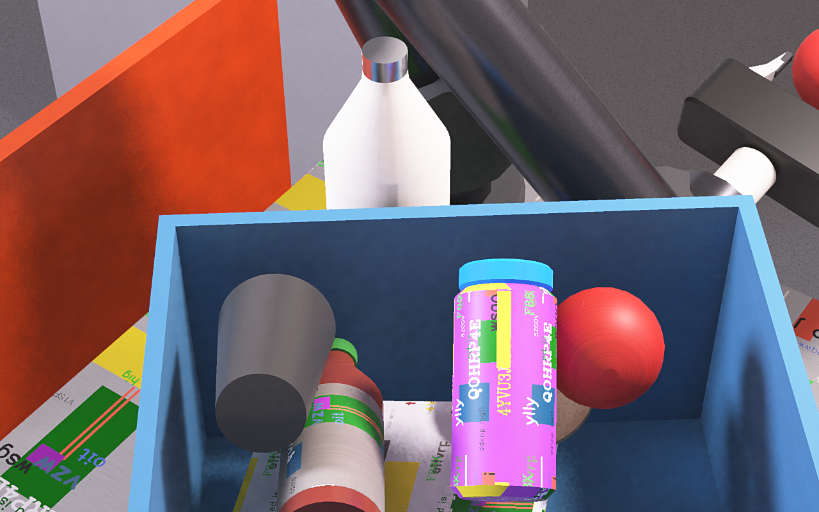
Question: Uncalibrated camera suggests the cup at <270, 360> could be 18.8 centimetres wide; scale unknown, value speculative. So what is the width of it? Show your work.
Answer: Distance from the camera: about 96.7 cm
Edge pixels: (218, 346), (320, 380)
Size in pixels = sqrt((320 - 218)^2 + (380 - 346)^2) = 108 px
Focal length: about 1590 px
Real size = distance from the camera * size in pixels / focal length = 96.7 * 108 / 1590 = 6.6 cm
